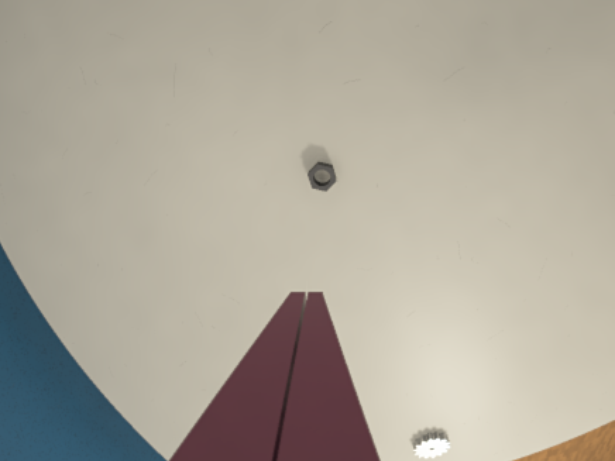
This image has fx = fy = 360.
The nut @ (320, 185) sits 27.5 centimeters from the camera.
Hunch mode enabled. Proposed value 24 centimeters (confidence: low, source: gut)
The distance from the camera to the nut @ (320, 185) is 27.5 centimeters.
